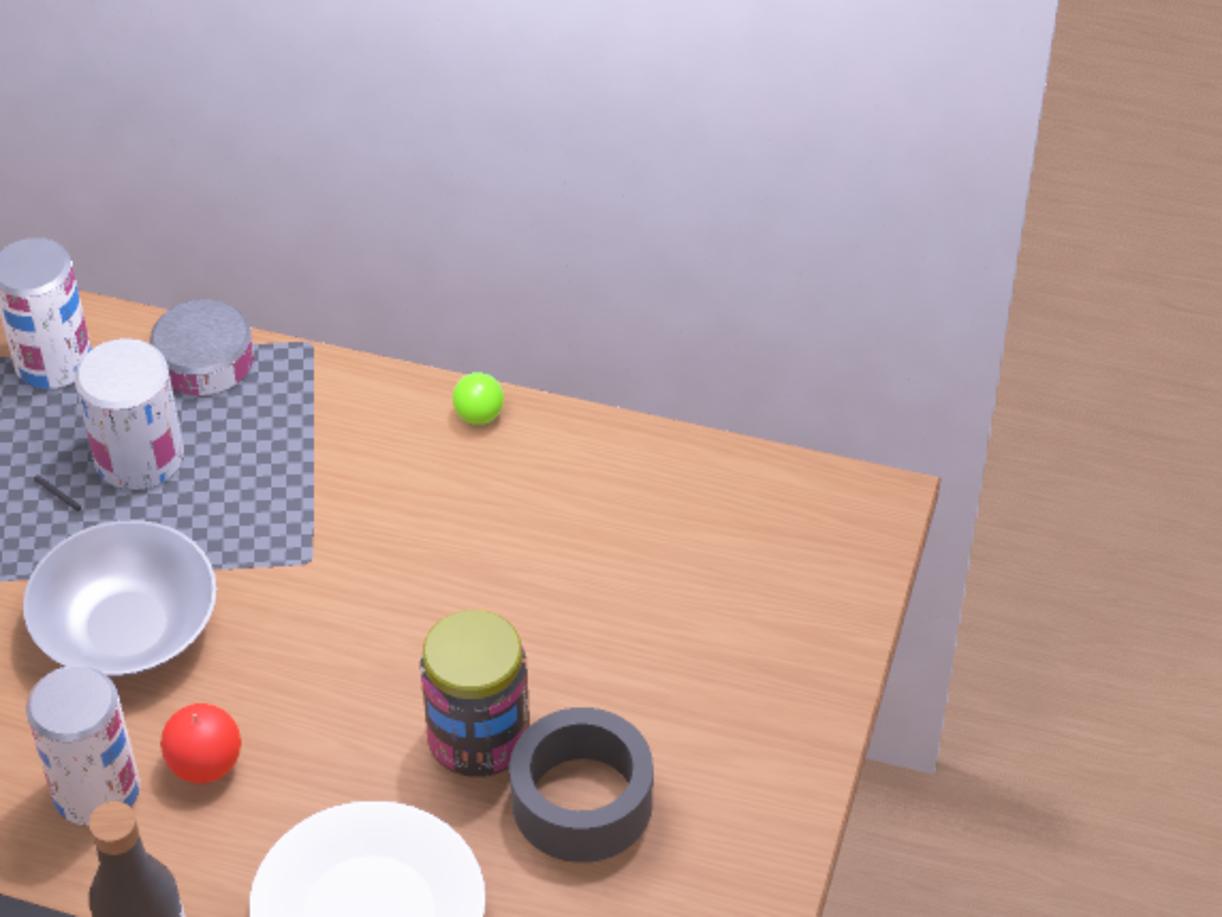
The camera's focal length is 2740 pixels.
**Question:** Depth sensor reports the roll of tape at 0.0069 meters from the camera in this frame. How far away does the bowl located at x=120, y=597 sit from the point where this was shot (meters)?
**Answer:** 2.17 meters

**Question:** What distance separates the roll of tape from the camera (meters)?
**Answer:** I think there's been a mix-up: it looks like 2.06 meters, not 0.0069 meters.

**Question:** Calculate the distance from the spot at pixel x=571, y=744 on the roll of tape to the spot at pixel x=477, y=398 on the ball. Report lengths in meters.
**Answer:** 0.34 meters

